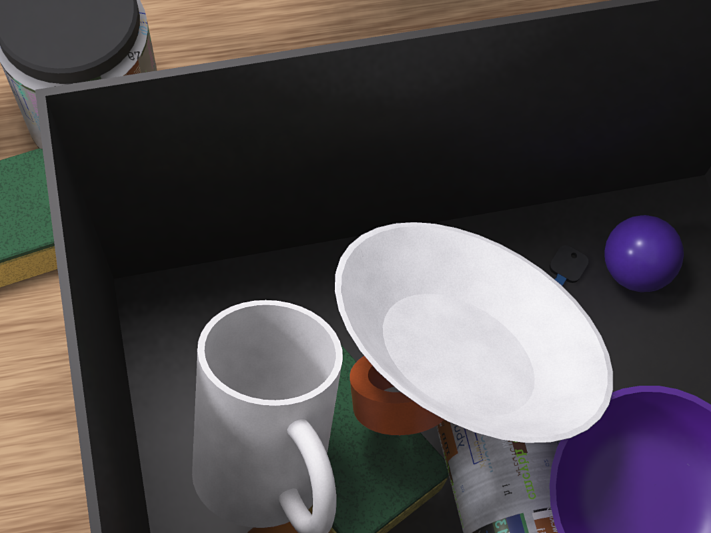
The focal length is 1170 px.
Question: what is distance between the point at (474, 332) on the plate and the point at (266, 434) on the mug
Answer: The distance from the point at (474, 332) on the plate to the point at (266, 434) on the mug is 129 millimeters.

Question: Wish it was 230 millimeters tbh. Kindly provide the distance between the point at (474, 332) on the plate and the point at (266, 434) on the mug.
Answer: Taking depth into account, the point at (474, 332) on the plate and the point at (266, 434) on the mug are 129 millimeters apart.

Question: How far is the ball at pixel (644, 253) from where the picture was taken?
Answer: The distance from the camera to the ball at pixel (644, 253) is 703 millimeters.

